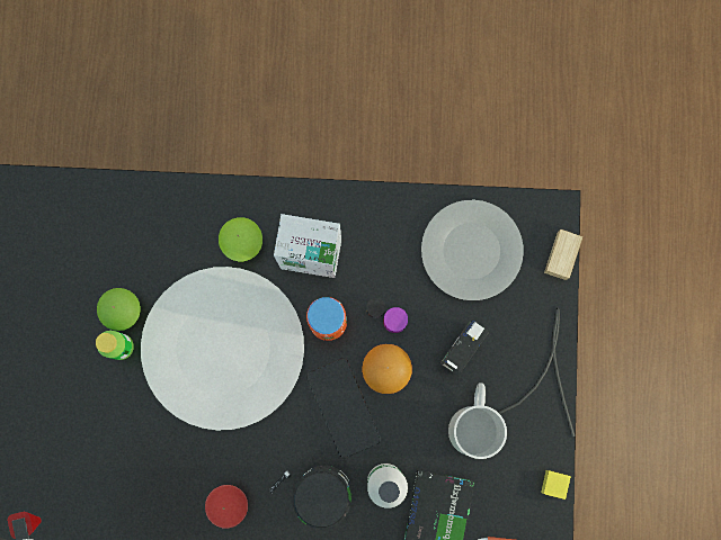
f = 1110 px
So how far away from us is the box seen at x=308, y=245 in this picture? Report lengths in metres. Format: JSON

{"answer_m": 1.7}

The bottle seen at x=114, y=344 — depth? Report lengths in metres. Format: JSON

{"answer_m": 1.73}

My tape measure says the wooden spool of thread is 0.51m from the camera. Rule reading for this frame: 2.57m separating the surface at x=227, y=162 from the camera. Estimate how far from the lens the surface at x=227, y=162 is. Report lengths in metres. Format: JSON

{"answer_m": 2.57}

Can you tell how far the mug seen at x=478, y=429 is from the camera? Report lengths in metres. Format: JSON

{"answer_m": 1.82}

